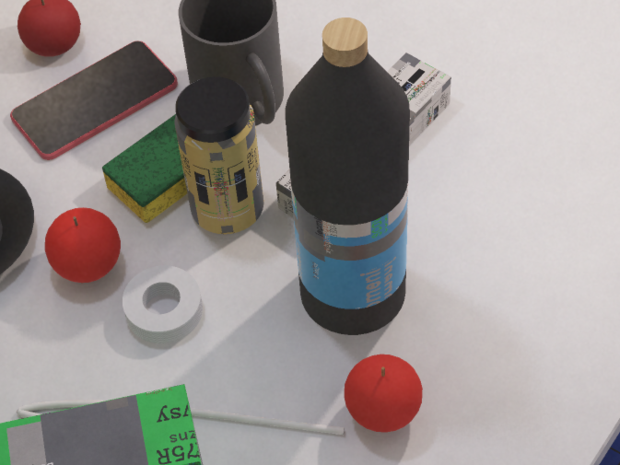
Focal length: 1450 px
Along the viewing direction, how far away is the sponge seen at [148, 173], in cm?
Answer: 126.4 cm
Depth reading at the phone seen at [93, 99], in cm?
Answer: 134.5 cm
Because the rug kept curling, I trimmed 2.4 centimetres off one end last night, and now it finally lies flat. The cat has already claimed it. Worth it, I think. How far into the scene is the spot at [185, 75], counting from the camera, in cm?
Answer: 136.8 cm
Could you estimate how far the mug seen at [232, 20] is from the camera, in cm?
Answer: 132.9 cm
